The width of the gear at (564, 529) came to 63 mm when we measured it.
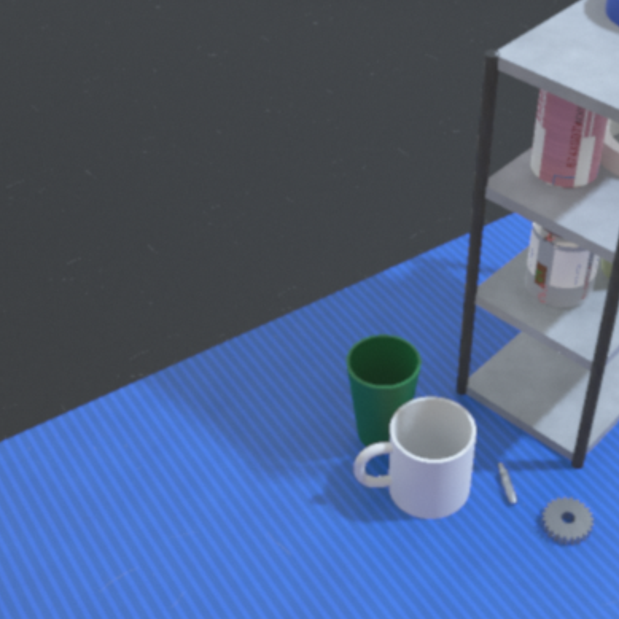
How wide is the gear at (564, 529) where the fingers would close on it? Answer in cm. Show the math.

Actual span ≈ 6.3 cm (given)
So the width is 6.3 cm.
